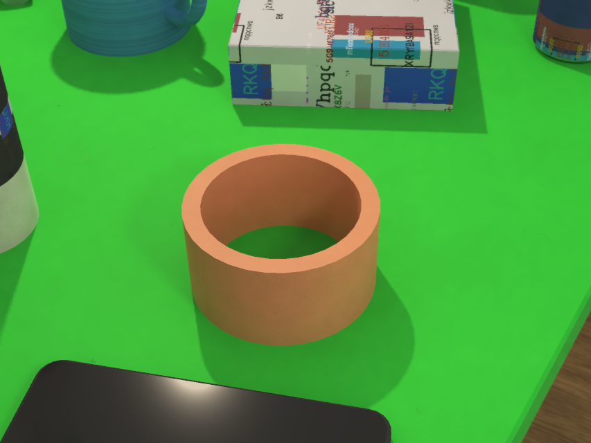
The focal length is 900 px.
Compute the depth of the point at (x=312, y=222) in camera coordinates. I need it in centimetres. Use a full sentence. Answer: The point at (x=312, y=222) is at a depth of 47.8 centimeters.
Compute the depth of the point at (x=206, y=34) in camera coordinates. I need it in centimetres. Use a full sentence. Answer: The point at (x=206, y=34) is at a depth of 63.7 centimeters.
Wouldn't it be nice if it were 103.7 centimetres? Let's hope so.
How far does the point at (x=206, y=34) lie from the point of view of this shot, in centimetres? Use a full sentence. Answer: The depth of the point at (x=206, y=34) is 63.7 centimeters.
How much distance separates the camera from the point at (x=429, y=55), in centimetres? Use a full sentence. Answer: The camera is separated from the point at (x=429, y=55) by 53.6 centimeters.
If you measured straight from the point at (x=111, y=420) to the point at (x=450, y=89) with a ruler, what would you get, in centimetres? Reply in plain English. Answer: Straight-line distance, the point at (x=111, y=420) to the point at (x=450, y=89): 29.4 centimeters.
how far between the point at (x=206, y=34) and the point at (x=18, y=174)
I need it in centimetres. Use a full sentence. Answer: Measured point to point, the point at (x=206, y=34) and the point at (x=18, y=174) are 22.3 centimeters apart.
